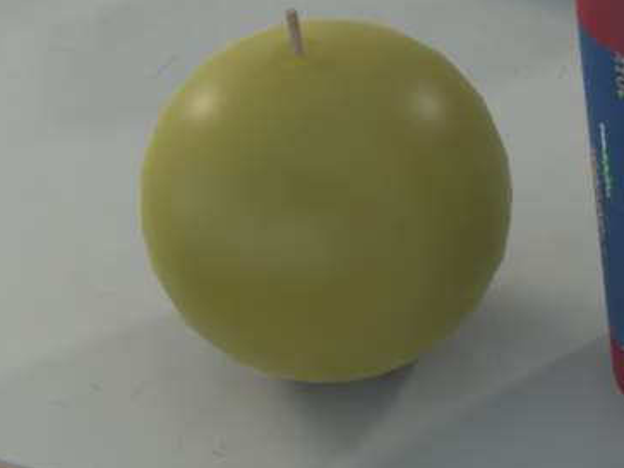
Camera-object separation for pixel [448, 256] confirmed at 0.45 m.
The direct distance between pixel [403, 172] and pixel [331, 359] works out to 0.045 m.
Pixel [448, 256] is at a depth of 0.45 m.
